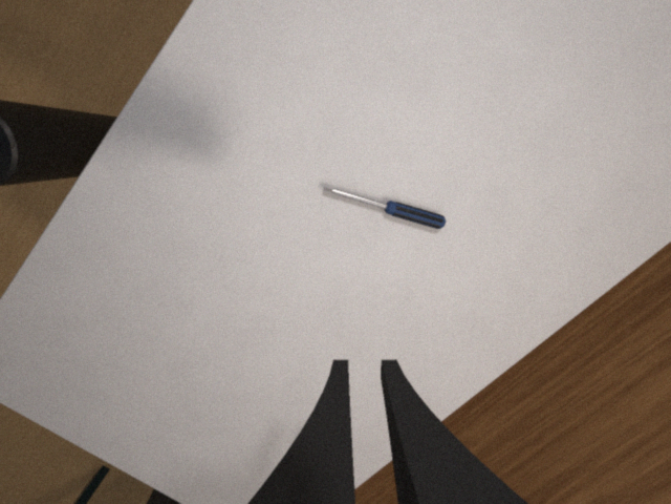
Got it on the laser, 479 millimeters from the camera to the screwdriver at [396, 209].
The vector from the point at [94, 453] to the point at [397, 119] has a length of 861 millimeters.
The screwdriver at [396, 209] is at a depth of 479 millimeters.
